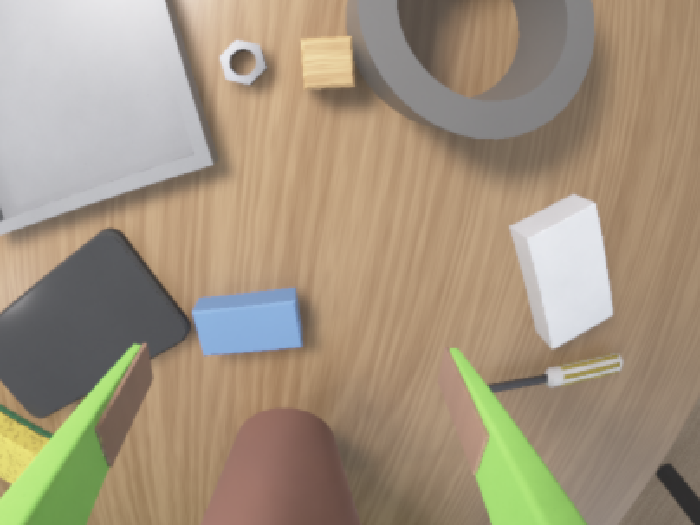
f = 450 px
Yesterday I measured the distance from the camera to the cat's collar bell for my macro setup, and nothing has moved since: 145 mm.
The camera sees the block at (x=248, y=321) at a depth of 222 mm.
